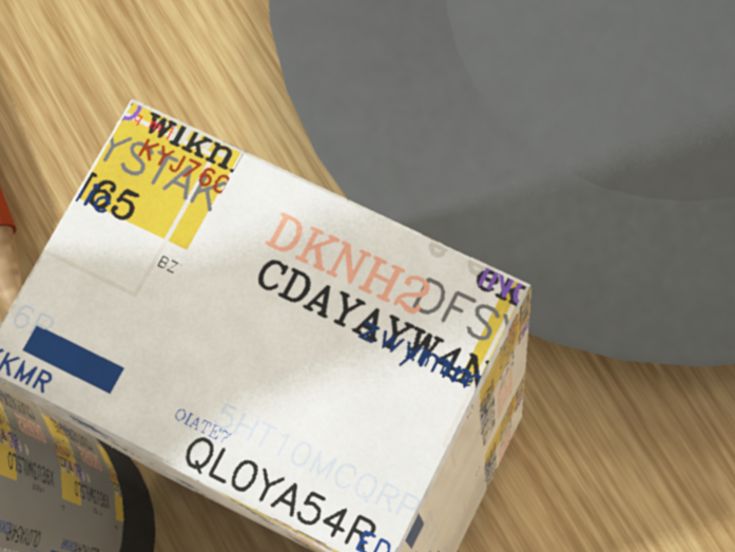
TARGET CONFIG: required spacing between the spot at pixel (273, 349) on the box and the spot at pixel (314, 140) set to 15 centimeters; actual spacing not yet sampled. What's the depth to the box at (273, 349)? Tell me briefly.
30.1 centimeters, roughly.
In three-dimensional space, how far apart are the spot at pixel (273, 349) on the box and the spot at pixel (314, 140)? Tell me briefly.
It's about 17.3 centimeters.
